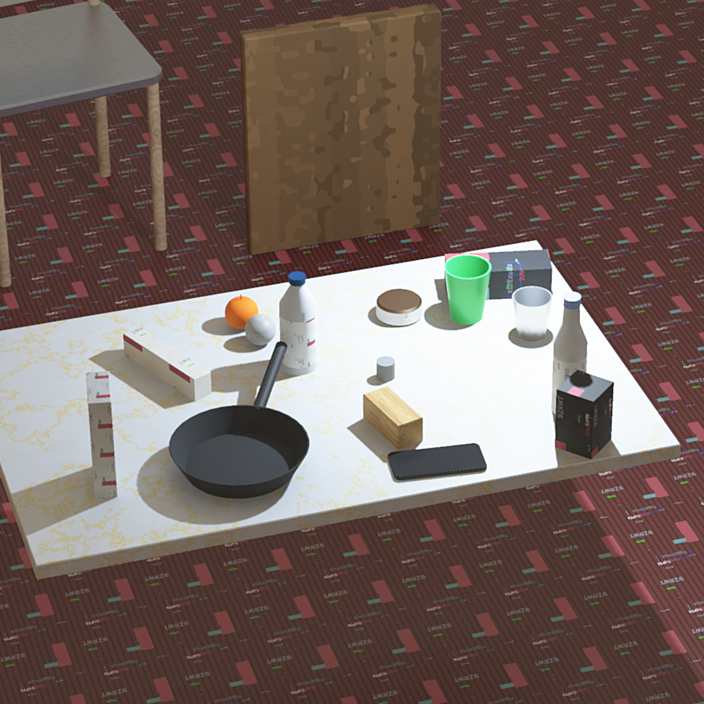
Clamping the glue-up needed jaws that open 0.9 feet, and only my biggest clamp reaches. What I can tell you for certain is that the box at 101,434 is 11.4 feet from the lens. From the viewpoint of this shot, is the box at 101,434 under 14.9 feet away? yes
